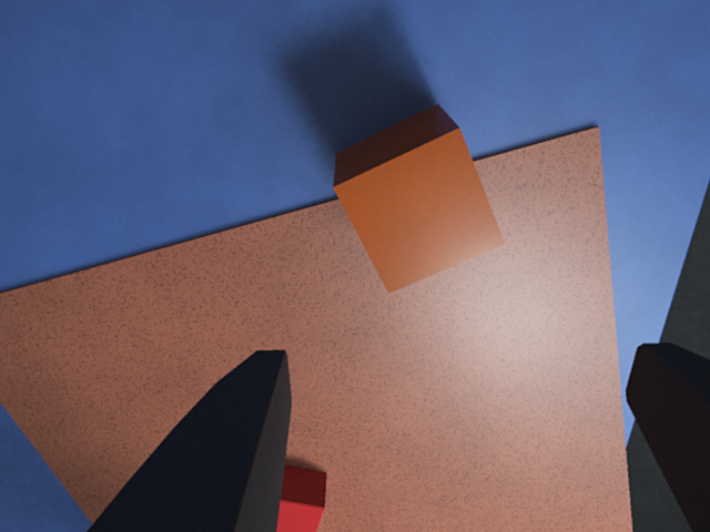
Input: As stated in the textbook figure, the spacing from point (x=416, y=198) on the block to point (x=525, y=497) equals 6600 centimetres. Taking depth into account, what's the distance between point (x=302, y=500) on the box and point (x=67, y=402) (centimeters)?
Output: 16.4 centimetres
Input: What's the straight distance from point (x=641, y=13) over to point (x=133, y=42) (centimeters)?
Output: 24 centimetres
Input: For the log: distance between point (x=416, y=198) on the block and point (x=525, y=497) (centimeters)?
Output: That 6600 centimetres doesn't fit this picture. I'd estimate 27.4 centimetres.
